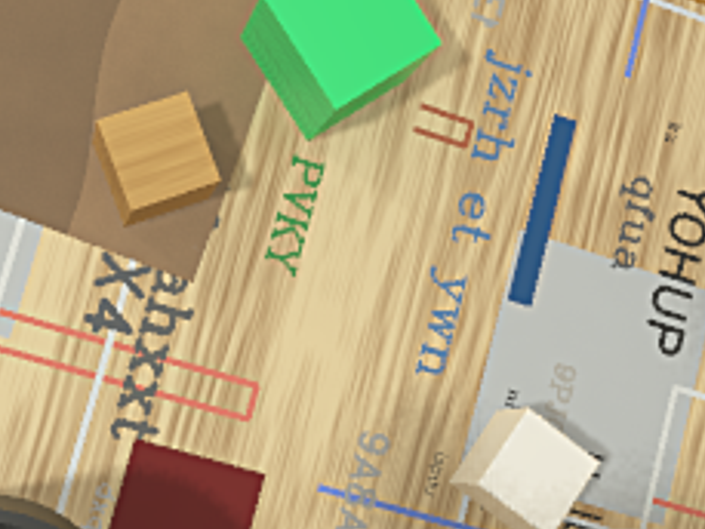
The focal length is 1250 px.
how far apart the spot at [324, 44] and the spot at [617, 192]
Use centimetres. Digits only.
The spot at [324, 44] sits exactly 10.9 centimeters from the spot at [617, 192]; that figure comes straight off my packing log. 10.9
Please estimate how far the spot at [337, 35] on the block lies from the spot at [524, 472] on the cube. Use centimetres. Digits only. 12.7
